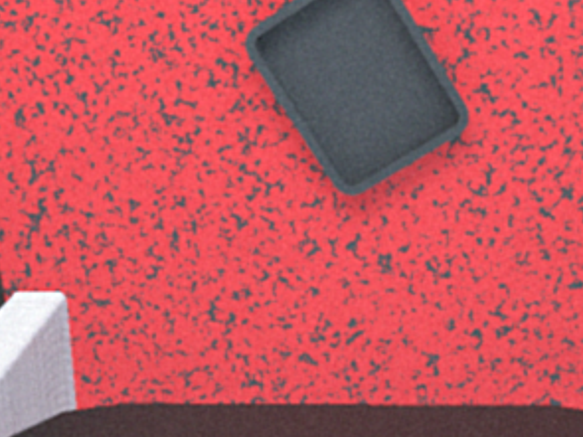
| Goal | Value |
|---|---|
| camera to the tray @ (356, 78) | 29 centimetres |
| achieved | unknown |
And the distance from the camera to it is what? Approx. 36.8 centimetres
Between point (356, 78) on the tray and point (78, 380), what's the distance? Approx. 21.7 centimetres
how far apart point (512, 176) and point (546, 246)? Approx. 3.9 centimetres
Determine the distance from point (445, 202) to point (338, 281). Approx. 6.7 centimetres
